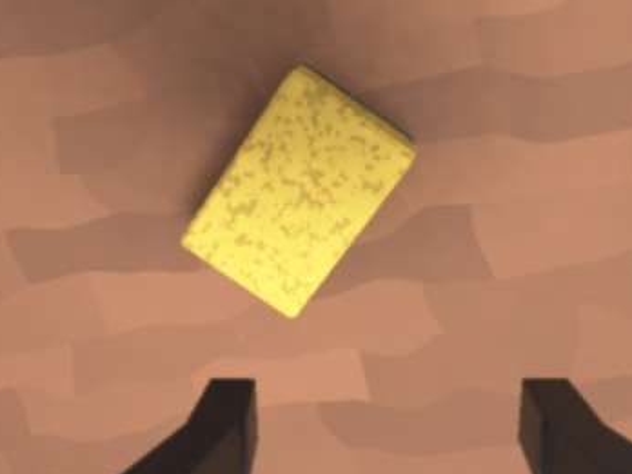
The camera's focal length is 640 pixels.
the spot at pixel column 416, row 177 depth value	0.266 metres
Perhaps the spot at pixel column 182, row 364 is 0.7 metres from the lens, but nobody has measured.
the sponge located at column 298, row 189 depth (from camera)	0.25 metres
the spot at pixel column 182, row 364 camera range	0.321 metres
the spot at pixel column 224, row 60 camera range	0.26 metres
